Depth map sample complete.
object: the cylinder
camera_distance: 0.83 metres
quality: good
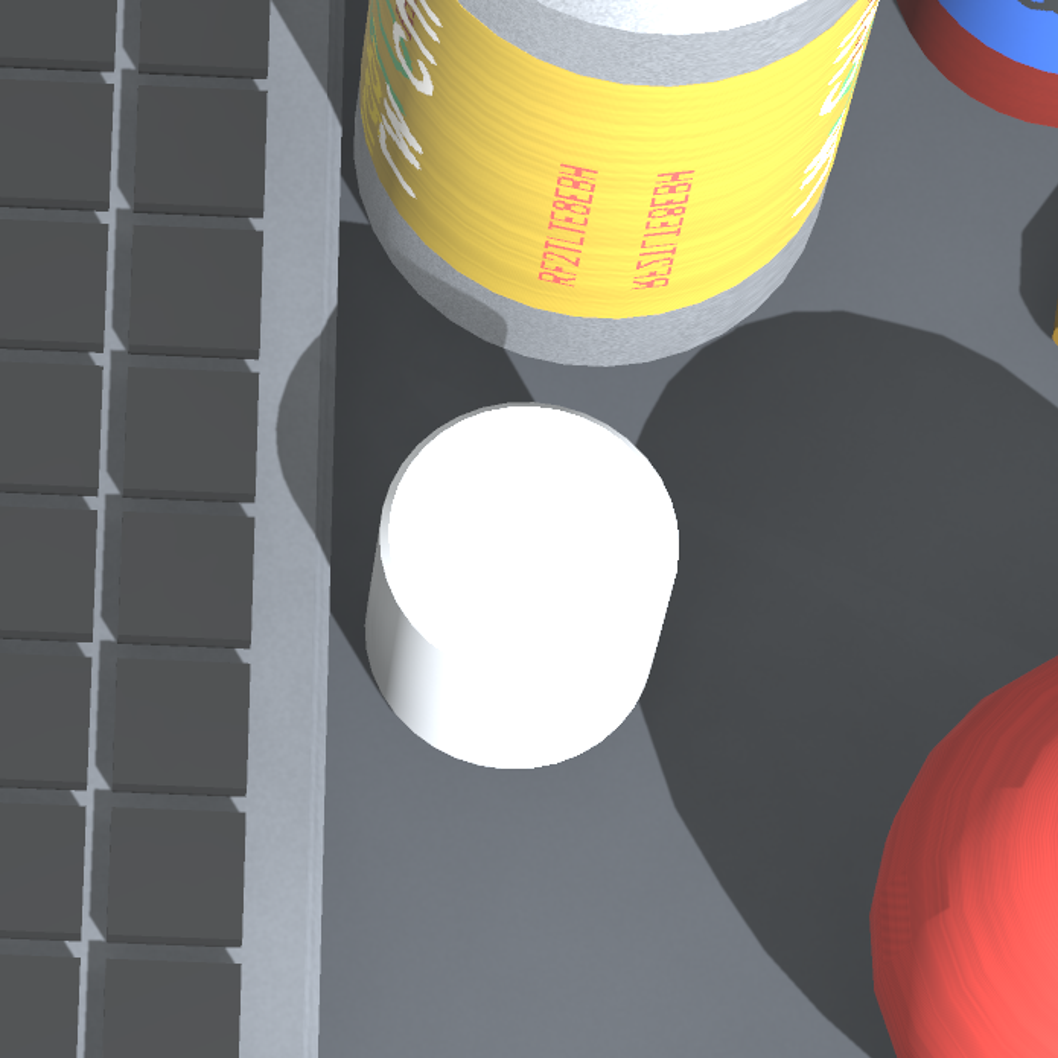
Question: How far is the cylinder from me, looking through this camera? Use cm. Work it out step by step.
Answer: Distance = 83.0 cm (from the question)
Answer: 83.0 cm
